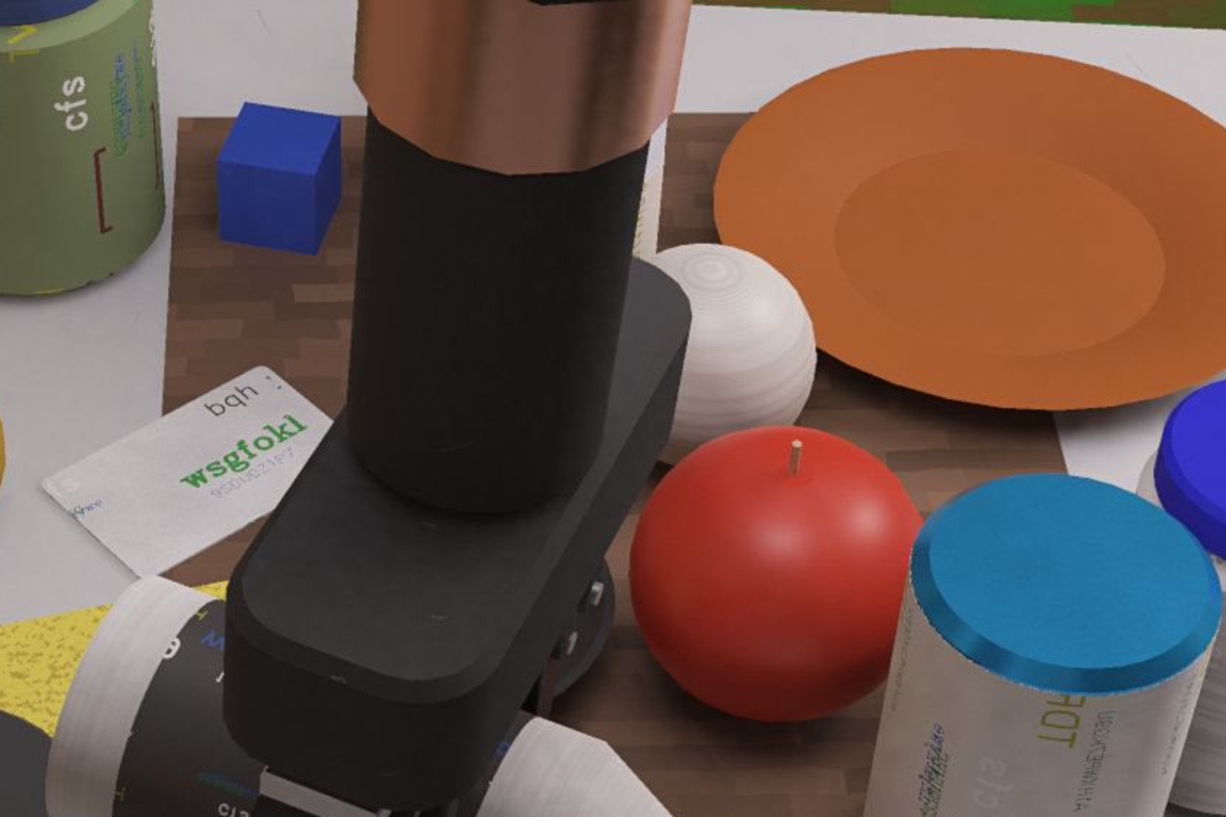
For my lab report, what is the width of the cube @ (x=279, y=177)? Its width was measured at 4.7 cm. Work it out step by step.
True size = 4.7 cm, as given
So the width is 4.7 cm.
